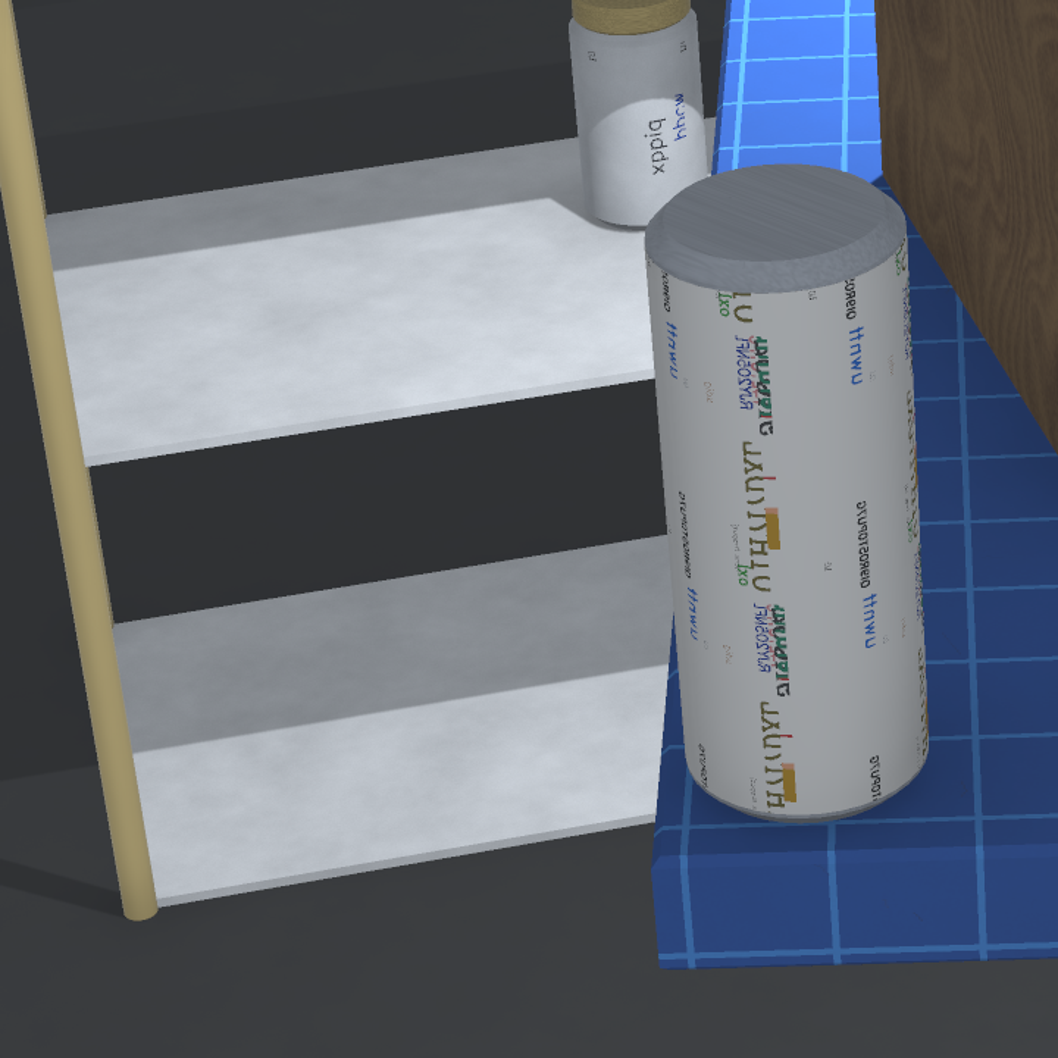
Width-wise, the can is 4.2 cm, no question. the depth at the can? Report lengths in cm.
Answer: The depth is 64.2cm.
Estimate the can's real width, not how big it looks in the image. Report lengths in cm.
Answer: It's 4.2cm, as stated.
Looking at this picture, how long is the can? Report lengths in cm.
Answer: 11.2cm end to end.
